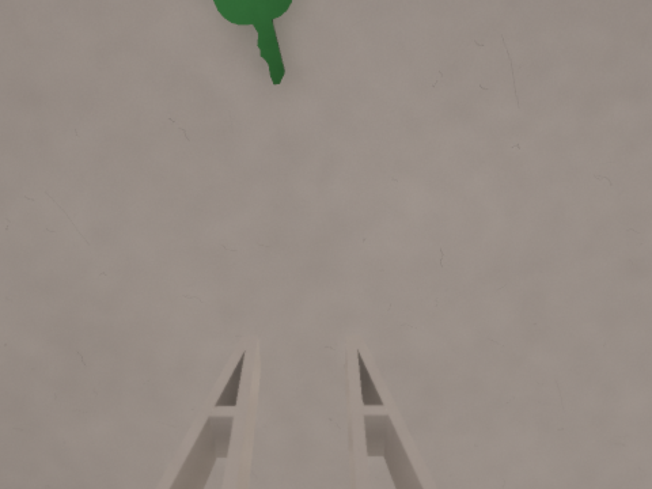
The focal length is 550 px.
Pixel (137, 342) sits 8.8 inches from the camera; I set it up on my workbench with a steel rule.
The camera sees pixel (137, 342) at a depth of 8.8 inches.
